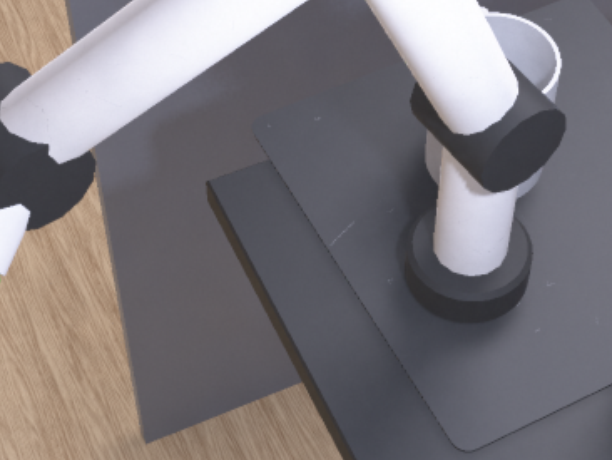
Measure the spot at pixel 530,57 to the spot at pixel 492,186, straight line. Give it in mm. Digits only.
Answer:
202
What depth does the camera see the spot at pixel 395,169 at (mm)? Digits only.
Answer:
1180
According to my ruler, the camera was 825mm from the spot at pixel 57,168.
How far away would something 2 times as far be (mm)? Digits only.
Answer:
1650
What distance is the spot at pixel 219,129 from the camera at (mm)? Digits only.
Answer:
1524
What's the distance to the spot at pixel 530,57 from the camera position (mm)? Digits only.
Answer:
1051
